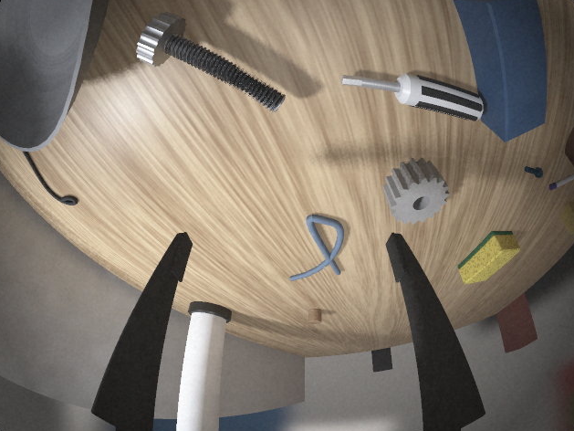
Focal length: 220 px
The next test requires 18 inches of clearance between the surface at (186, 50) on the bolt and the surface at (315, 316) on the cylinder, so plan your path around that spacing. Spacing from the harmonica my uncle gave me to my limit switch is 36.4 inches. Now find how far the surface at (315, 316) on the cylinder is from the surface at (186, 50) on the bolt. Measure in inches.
15.9 inches.
